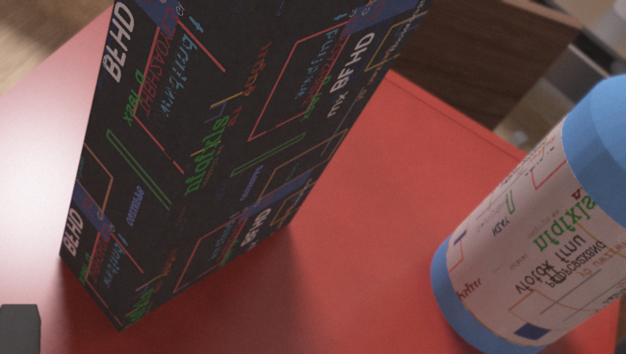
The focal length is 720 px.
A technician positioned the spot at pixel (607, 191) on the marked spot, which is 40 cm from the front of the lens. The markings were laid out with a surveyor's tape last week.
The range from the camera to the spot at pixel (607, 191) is 40 cm.
